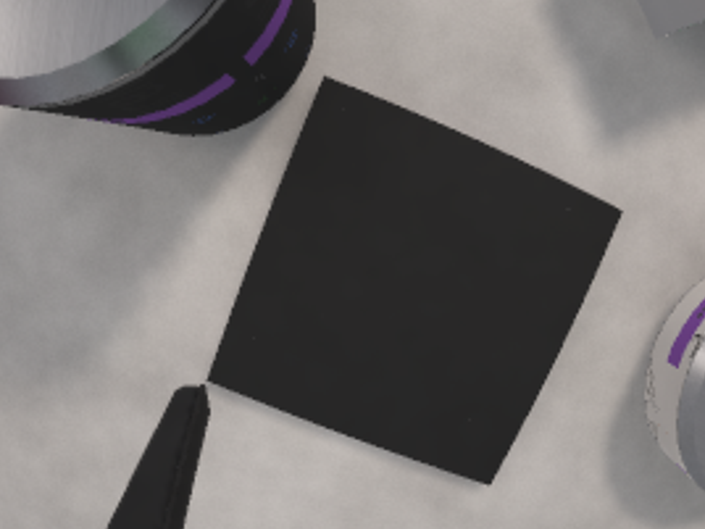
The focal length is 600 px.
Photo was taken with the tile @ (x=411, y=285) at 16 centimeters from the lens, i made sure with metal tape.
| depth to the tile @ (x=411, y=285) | 16 centimeters |
